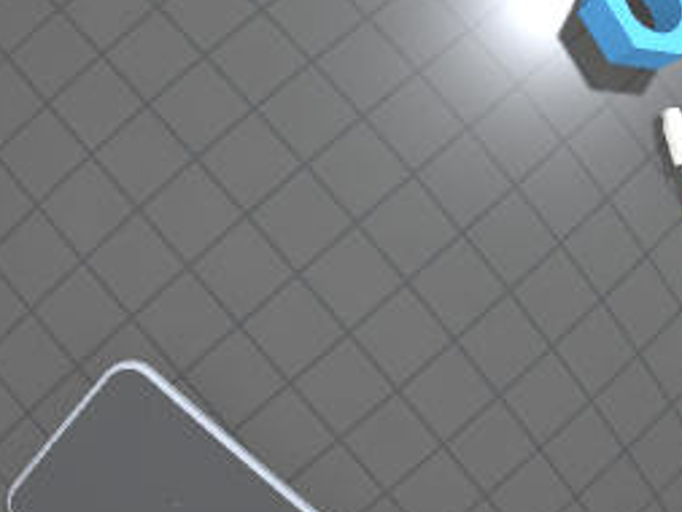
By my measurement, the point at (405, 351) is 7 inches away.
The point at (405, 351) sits 7 inches from the camera.
